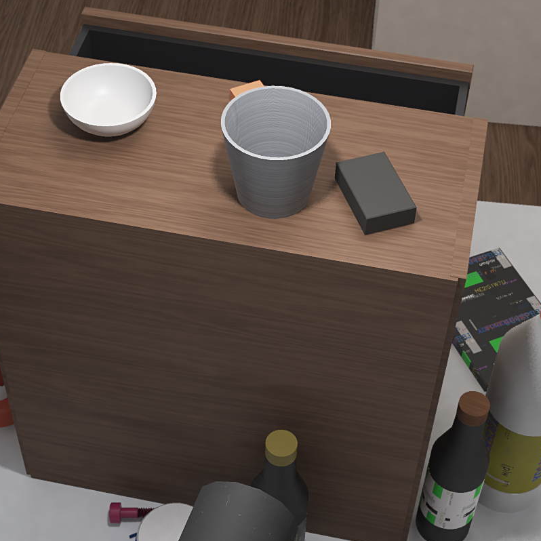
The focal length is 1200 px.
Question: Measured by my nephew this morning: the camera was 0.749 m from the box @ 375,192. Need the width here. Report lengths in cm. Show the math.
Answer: Depth = 74.9 cm, as given
Edge pixels: (350, 205), (400, 179)
Span in the image = √((400 - 350)² + (205 - 179)²) = 56 px
Actual span = depth × span in the image / focal length = 74.9 × 56 / 1200 = 3.5 cm
